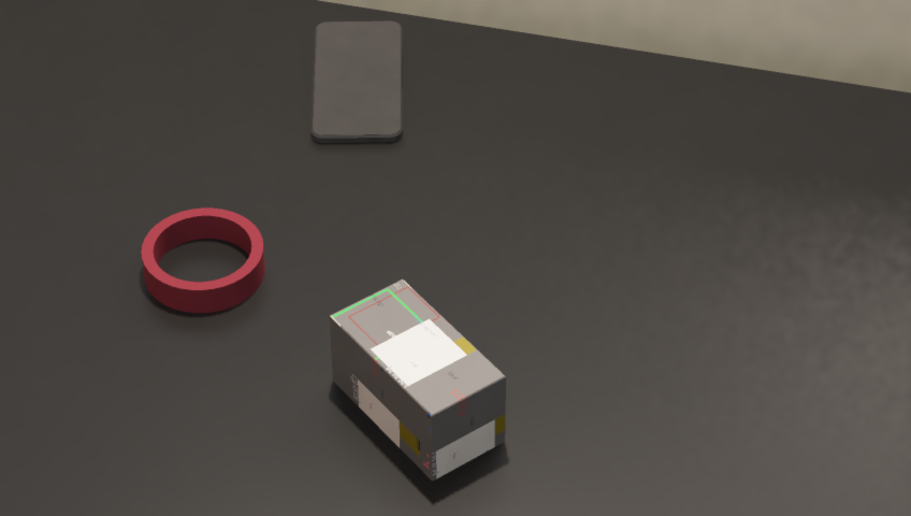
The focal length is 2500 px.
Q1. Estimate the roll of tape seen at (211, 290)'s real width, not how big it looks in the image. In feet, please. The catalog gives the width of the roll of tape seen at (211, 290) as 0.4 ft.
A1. The true width of the roll of tape seen at (211, 290) is 0.4 ft.

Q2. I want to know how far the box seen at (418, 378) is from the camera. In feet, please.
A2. The distance from the camera to the box seen at (418, 378) is 7.6 ft.

